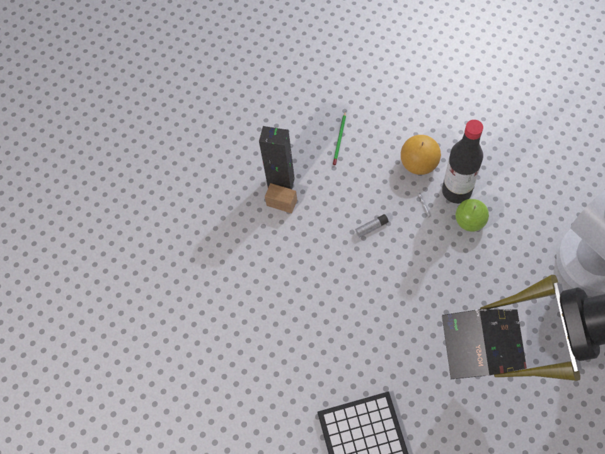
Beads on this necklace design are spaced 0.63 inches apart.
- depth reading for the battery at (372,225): 58.3 inches
